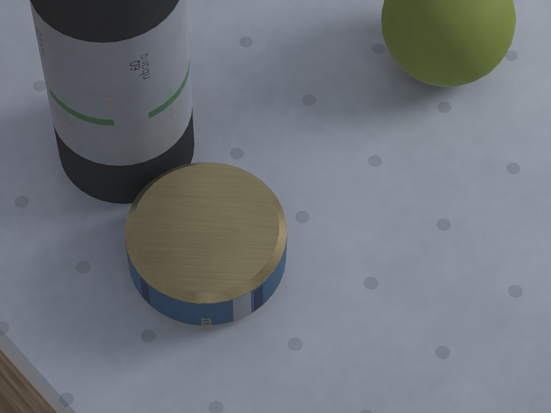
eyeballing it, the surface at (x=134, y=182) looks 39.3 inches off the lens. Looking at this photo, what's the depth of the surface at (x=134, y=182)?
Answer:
35.6 inches.
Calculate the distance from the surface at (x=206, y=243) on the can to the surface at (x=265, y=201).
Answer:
1.6 inches.
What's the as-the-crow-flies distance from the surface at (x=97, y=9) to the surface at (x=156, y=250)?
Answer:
5.9 inches.
